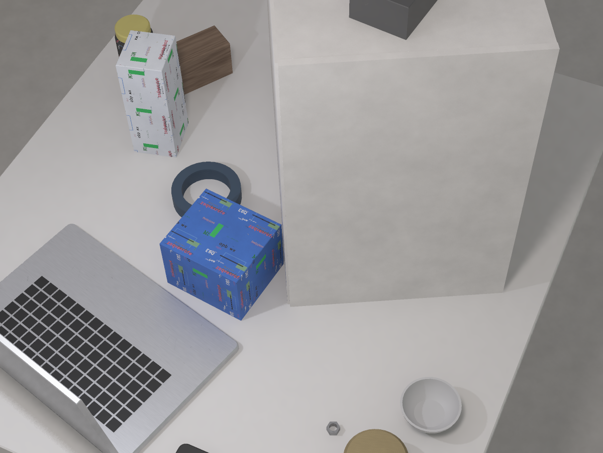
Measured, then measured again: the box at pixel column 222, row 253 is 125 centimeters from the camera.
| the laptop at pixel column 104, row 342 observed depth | 126 centimeters |
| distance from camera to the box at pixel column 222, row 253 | 125 centimeters |
